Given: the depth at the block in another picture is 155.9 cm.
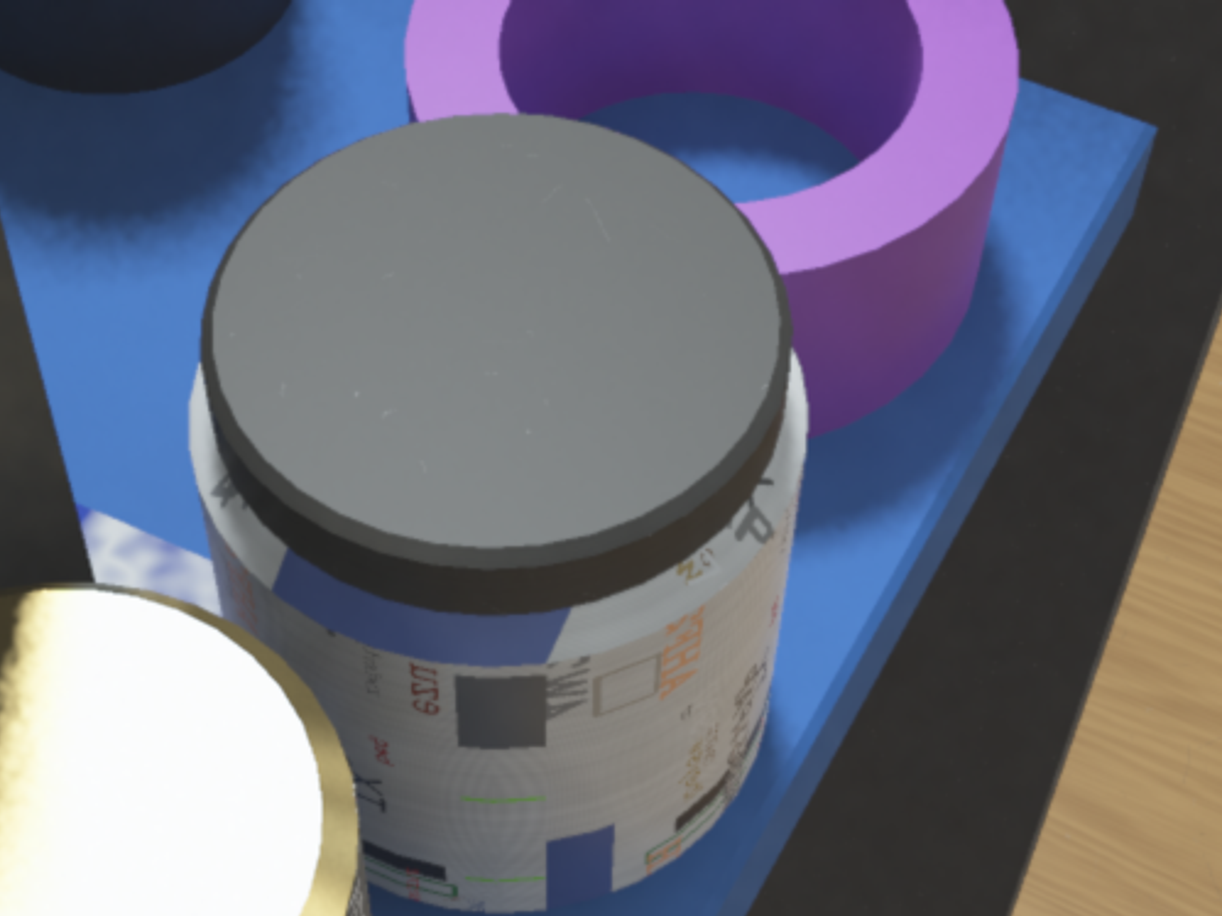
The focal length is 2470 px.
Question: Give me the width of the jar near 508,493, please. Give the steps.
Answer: Distance from the camera ~ 35.1 cm
Edge pixels: (212, 563), (801, 459)
Size in the image = sqrt((801 - 212)**2 + (563 - 459)**2) = 598 px
Physical size = distance from the camera * size in the image / focal length = 35.1 * 598 / 2470 = 8.5 cm
